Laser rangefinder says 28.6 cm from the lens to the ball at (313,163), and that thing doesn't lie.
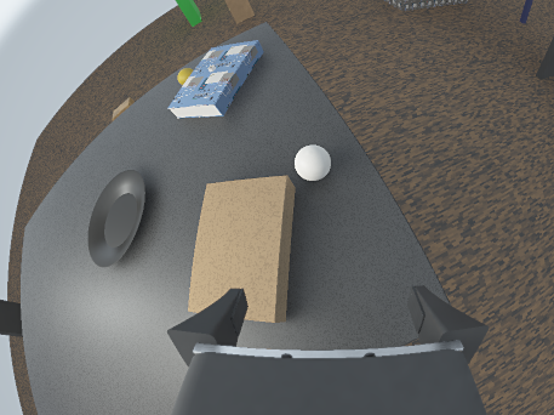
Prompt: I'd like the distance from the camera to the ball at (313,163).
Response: 28.6 cm

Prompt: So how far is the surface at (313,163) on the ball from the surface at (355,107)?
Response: 110 cm

